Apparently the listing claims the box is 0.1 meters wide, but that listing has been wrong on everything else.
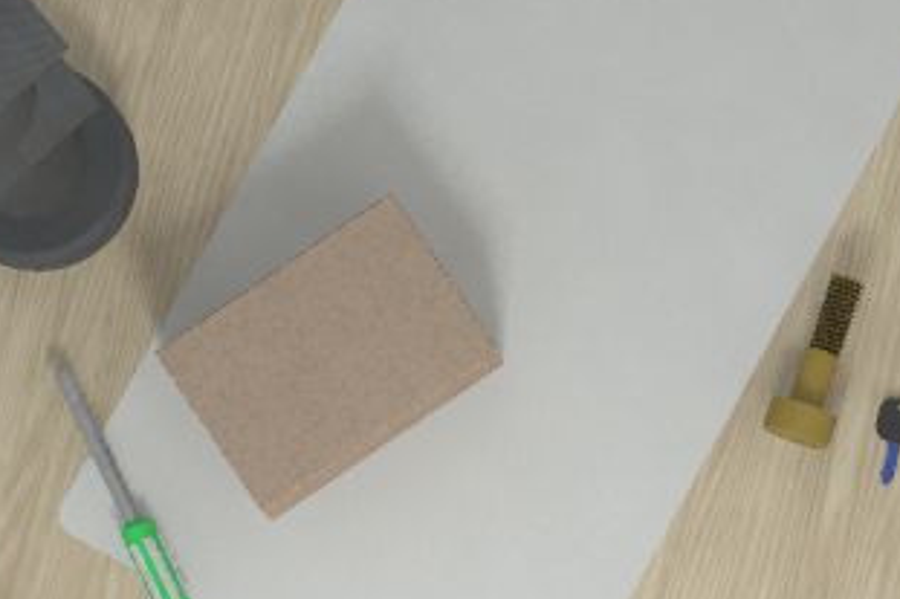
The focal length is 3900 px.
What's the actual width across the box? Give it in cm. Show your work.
Distance ≈ 167.8 cm
Opposite edges: (211, 437), (446, 279)
Apparent span = sqrt((446 - 211)^2 + (437 - 279)^2) = 283 px
Real span = distance * apparent span / focal length = 167.8 * 283 / 3900 = 12.2 cm
